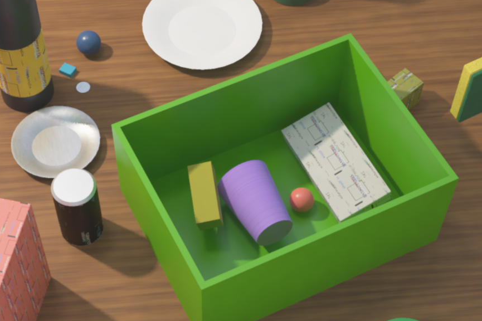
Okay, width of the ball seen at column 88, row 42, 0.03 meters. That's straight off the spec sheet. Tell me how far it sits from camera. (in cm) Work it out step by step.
Actual size = 3.0 cm (given)
Endpoints: (76, 42), (101, 42)
Apparent size = 101 − 76 = 25 px
Focal length ≈ 1030 px
Depth = focal length × actual size ÷ apparent size = 1030 × 3.0 ÷ 25 = 123.6 cm
